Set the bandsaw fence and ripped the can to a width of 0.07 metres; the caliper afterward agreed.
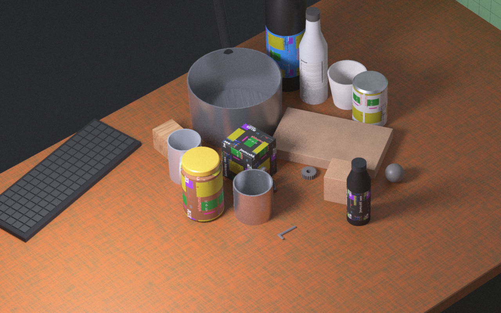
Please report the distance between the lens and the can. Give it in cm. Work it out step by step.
Physical size ≈ 7.0 cm (as stated)
Endpoints: (352, 98), (387, 98)
Size in pixels = 387 − 352 = 35 px
Focal length ≈ 2000 px
Distance from the camera = focal length × physical size ÷ size in pixels = 2000 × 7.0 ÷ 35 = 400.0 cm
